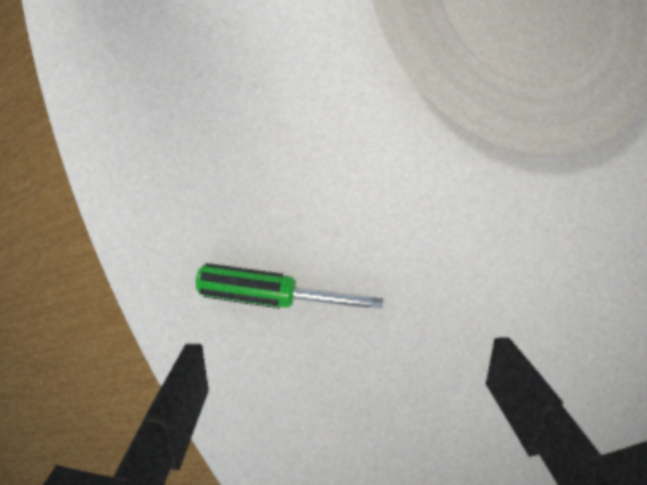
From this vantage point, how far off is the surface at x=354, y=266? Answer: 336 millimetres
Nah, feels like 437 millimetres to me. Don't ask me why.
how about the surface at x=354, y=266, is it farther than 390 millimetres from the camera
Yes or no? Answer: no
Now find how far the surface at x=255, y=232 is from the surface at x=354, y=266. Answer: 83 millimetres
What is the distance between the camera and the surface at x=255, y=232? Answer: 332 millimetres
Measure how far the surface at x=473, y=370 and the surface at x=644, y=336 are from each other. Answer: 199 millimetres
